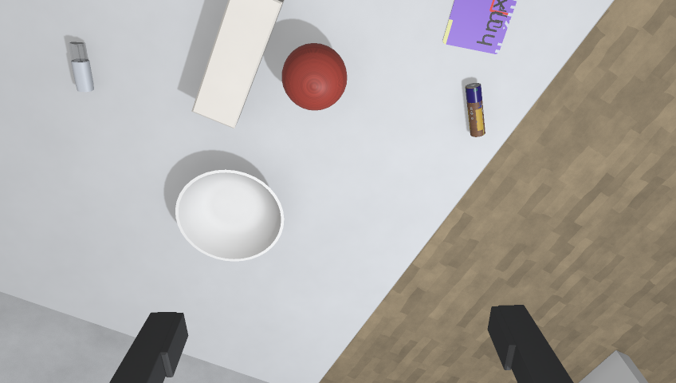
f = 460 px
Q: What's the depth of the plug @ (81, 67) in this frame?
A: About 16.1 inches.
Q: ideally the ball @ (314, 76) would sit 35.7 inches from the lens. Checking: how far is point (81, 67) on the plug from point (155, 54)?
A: About 2.5 inches.
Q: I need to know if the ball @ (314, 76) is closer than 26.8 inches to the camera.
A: Yes.
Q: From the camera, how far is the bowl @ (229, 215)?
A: About 19.5 inches.
